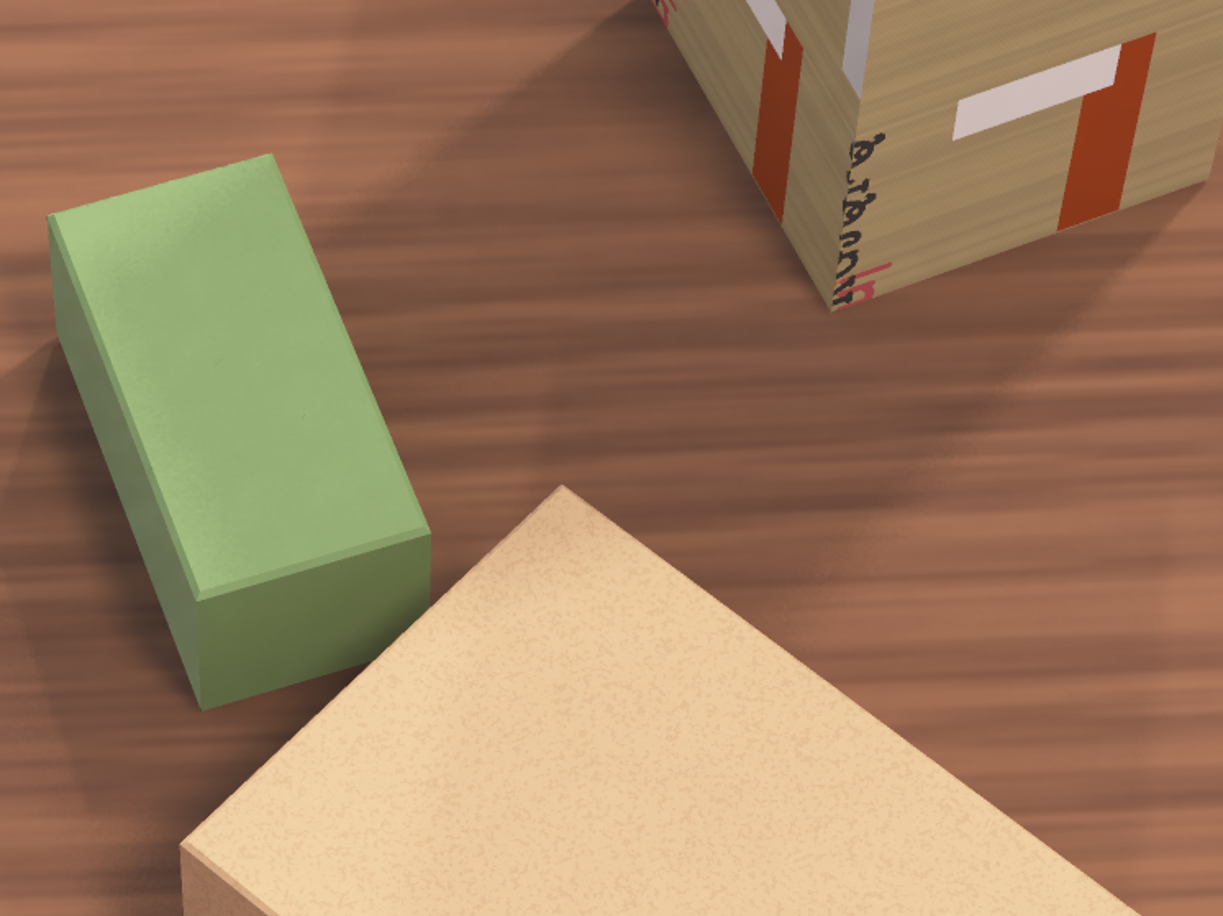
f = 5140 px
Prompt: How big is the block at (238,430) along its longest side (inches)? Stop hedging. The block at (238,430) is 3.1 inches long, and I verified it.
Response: 3.1

